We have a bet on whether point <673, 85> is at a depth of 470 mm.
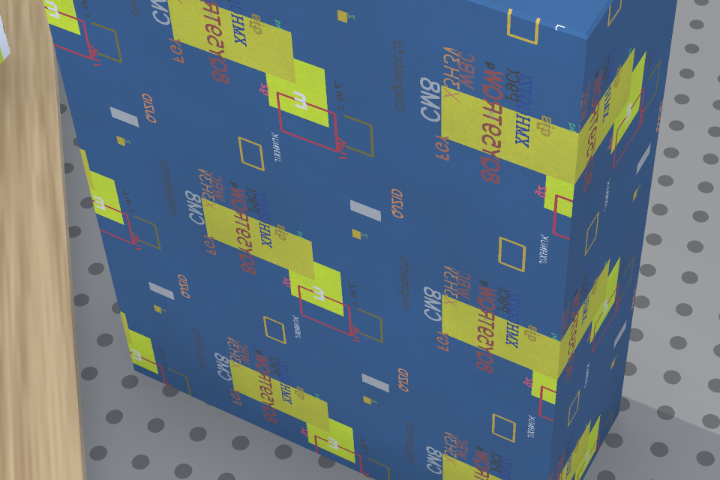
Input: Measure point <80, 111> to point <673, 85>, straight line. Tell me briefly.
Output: About 265 mm apart.
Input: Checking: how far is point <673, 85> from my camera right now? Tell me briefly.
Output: Estimated at 621 mm.
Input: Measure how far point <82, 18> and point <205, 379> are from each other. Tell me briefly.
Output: Looks like 148 mm.
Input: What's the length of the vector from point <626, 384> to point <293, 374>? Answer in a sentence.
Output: I'd say 116 mm.
